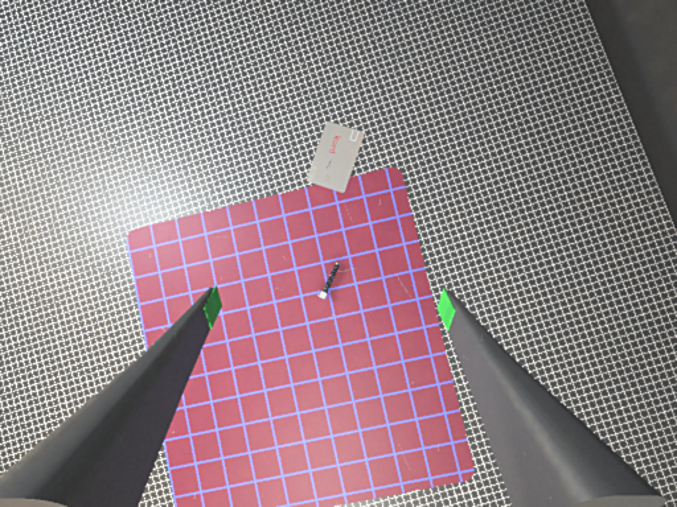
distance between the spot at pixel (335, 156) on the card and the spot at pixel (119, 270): 333 mm
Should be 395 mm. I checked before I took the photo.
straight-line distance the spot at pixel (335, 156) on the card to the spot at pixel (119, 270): 395 mm
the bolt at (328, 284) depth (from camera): 428 mm
